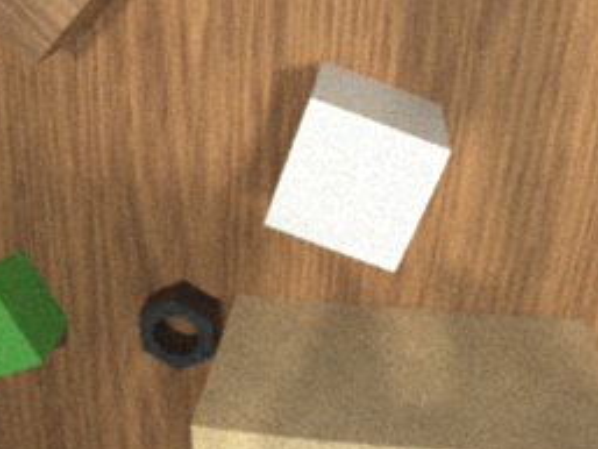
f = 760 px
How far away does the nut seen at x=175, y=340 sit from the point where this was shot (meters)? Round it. 0.33 meters.
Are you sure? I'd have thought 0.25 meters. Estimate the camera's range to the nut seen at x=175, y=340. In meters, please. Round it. 0.33 meters.
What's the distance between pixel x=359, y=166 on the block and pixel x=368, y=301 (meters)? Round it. 0.09 meters.
